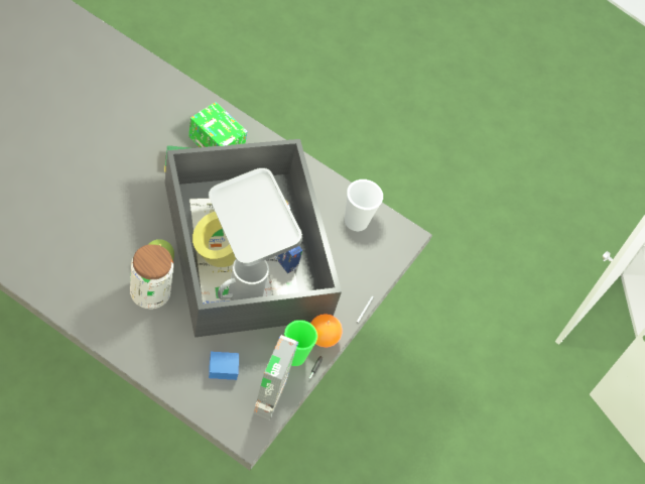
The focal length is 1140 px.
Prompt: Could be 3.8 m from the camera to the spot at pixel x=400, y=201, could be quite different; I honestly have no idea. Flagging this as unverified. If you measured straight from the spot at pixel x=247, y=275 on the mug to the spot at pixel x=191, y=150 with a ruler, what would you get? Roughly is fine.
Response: 0.3 m

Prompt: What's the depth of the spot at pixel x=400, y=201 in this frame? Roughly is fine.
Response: 3.4 m

